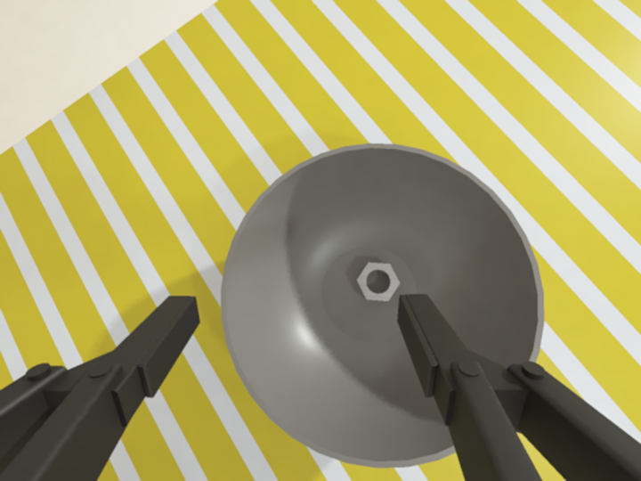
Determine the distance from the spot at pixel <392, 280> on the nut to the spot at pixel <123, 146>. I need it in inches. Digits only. 10.2
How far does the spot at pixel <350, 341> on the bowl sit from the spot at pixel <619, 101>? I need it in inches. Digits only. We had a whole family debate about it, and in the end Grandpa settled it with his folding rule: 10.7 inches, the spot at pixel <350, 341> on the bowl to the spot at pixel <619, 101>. 10.7
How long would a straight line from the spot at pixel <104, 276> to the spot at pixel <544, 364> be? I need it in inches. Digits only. 13.3
